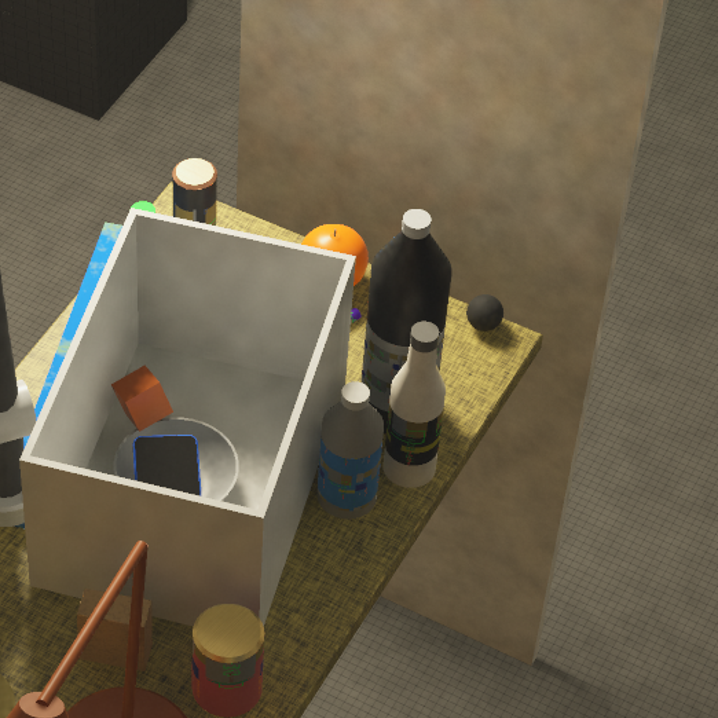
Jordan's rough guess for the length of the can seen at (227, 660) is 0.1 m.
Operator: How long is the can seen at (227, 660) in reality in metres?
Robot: 0.12
